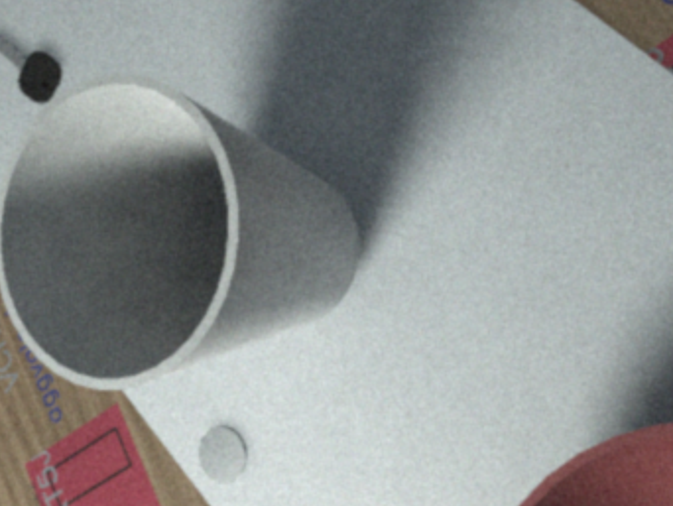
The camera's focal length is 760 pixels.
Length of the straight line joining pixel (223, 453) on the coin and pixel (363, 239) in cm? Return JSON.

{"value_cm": 10.7}

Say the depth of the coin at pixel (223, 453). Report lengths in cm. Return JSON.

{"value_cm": 31.3}

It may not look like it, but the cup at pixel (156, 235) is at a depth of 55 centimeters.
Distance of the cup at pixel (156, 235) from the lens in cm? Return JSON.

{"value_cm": 55}

